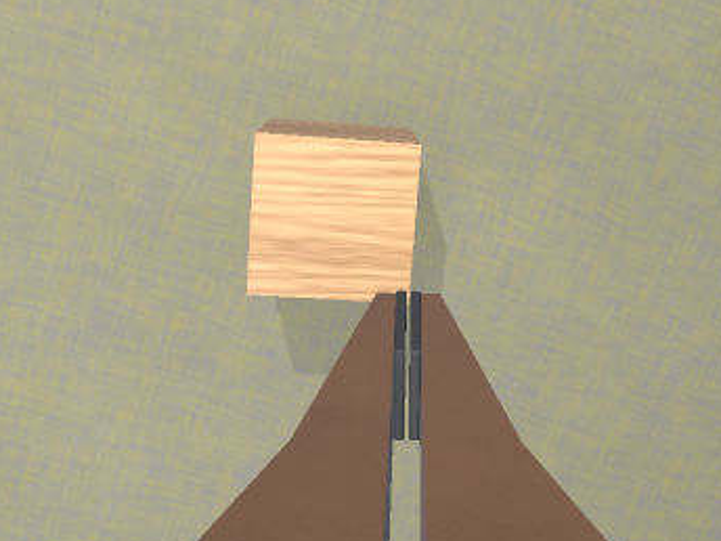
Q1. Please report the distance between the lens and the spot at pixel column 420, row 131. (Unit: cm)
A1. Close to 36 cm.

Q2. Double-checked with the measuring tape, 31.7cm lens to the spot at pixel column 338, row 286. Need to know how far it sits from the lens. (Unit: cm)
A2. 31.7 cm.

